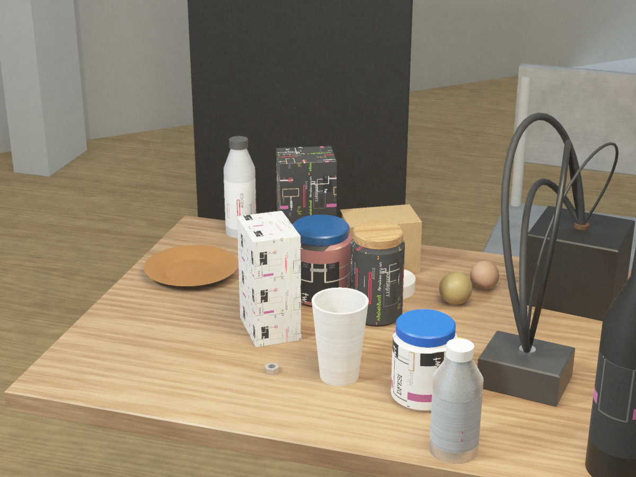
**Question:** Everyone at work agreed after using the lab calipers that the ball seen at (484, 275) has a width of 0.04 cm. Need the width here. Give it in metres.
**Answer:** It looks closer to 0.04 m, so I'd double-check that 0.04 cm.

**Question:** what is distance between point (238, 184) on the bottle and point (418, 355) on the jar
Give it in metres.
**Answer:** about 0.57 m

